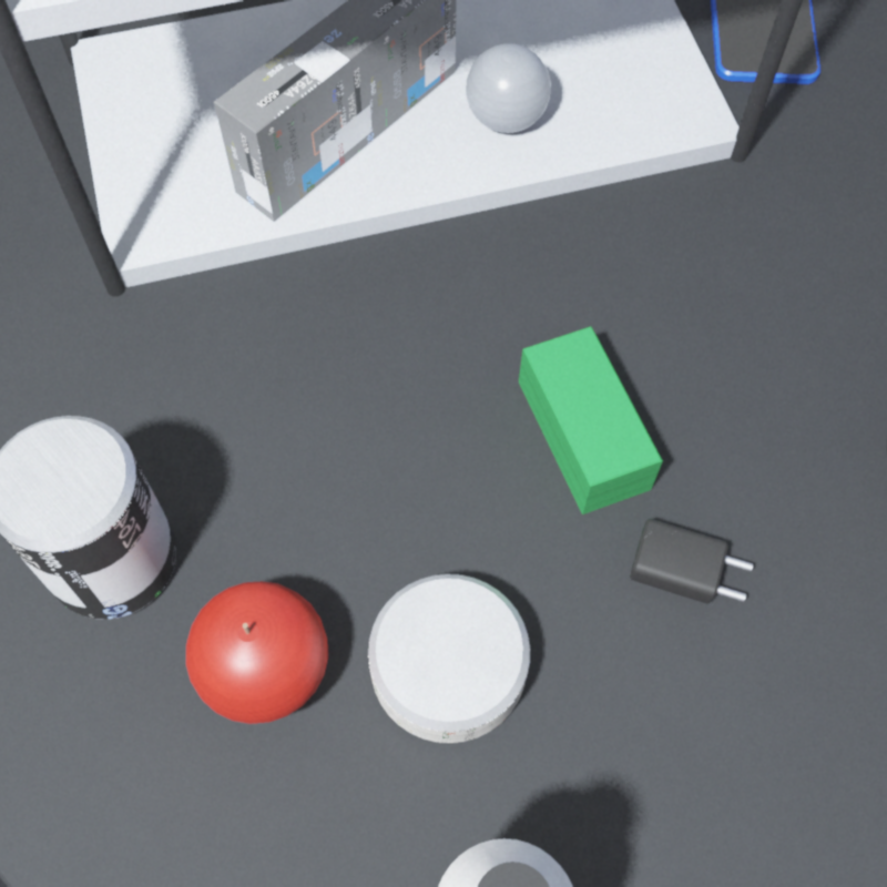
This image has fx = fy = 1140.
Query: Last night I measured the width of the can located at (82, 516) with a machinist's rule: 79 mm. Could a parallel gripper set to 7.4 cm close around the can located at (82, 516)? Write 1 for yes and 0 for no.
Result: 0
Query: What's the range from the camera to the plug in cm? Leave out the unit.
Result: 70.7
